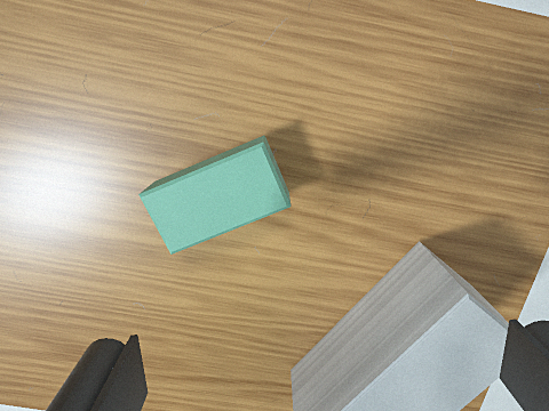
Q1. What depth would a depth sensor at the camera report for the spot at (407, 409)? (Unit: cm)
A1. 15.2 centimetres

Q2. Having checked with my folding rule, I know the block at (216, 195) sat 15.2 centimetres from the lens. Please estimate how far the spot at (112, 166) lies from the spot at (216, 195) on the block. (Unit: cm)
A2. 5.6 centimetres

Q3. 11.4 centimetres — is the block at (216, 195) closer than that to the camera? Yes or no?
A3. No

